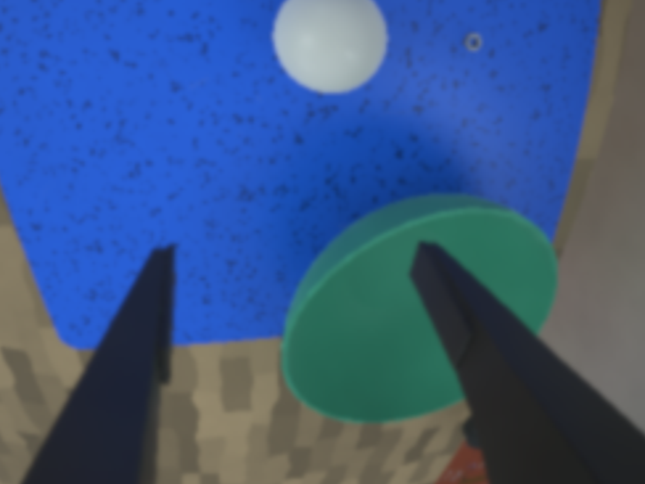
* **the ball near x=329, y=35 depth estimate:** 20.5 centimeters
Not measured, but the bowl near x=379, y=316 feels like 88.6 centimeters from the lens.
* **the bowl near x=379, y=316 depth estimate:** 39 centimeters
